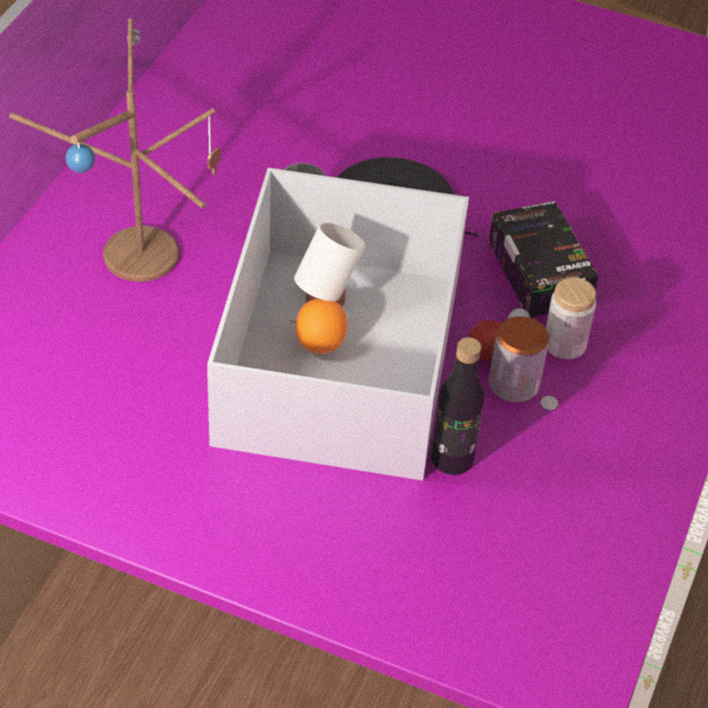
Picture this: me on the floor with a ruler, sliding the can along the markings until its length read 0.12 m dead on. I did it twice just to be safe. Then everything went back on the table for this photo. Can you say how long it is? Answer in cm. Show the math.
True size ~ 12.0 cm (as stated)
There's nothing to calculate: the length is 12.0 cm.
